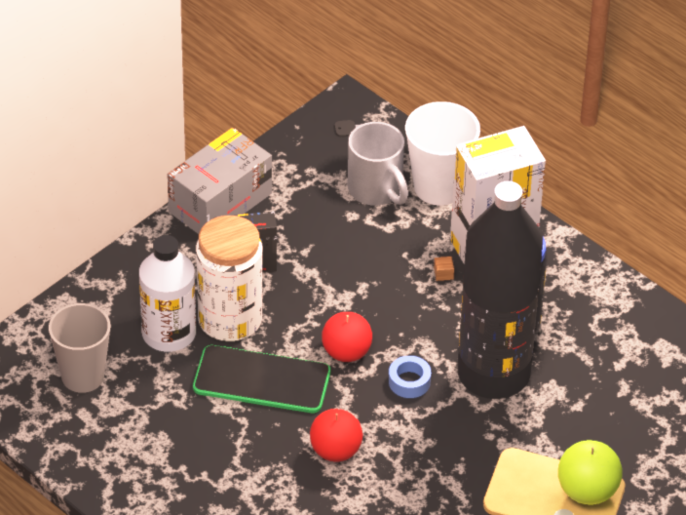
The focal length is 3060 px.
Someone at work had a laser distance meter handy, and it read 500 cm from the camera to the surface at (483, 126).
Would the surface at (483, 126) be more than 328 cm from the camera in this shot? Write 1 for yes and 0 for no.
1
